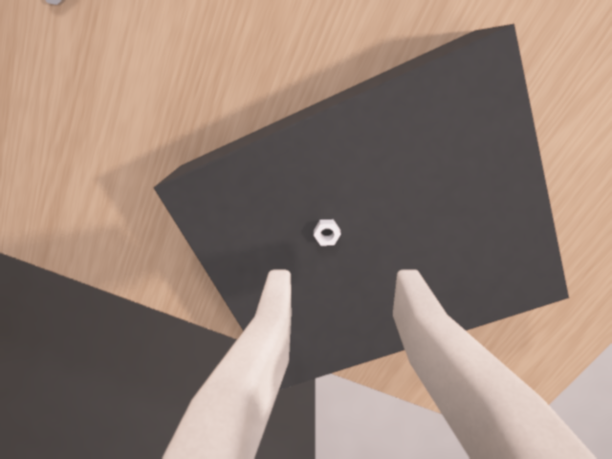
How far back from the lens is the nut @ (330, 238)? roughly 165 millimetres
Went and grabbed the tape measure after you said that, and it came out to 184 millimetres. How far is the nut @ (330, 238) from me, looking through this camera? 184 millimetres
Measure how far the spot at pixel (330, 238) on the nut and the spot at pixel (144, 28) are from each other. roughly 138 millimetres
